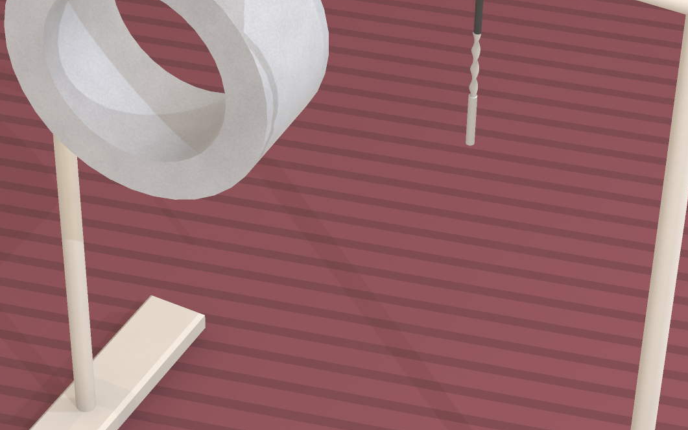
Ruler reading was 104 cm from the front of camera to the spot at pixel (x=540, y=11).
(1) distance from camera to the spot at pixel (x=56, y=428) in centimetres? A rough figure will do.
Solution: Around 81 cm
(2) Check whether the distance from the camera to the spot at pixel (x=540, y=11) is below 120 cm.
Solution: Yes
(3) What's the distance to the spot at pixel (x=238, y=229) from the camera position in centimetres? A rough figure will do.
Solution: Around 92 cm
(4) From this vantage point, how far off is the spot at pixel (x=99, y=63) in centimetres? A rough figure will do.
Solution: Around 69 cm
